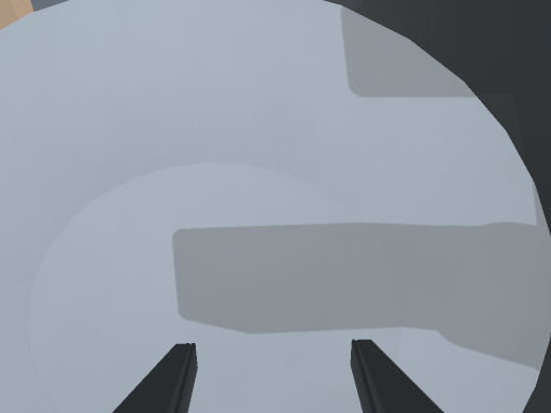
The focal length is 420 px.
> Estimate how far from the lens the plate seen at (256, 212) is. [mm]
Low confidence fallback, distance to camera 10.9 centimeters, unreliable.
Somewhere near 150 millimetres.
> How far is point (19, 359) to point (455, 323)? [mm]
~169 millimetres
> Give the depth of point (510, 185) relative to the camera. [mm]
That's 141 millimetres.
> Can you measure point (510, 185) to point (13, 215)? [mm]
About 167 millimetres apart.
